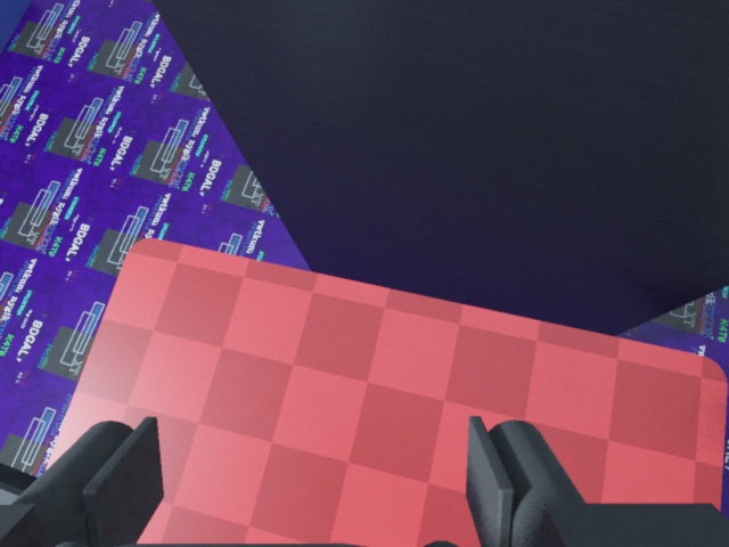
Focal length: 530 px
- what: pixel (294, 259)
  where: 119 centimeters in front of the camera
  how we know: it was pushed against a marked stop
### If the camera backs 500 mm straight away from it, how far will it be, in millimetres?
1690

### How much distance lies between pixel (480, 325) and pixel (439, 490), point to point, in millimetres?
73

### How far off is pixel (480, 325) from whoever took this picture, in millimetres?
242

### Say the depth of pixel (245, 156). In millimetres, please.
614

